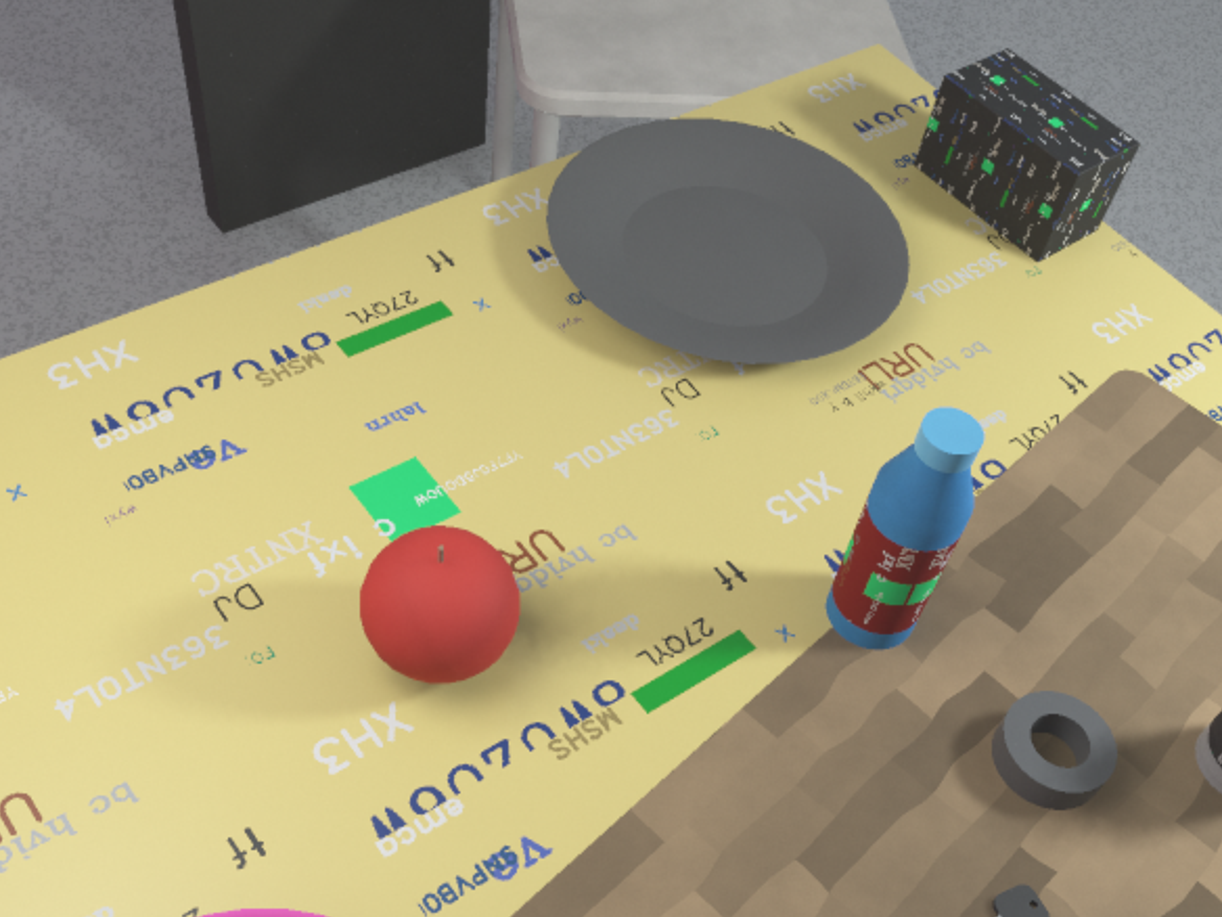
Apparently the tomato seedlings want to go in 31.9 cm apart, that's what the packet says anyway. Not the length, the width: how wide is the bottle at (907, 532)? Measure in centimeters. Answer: 4.8 cm
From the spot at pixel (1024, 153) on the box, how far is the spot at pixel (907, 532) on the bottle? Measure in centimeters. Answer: 39.3 cm
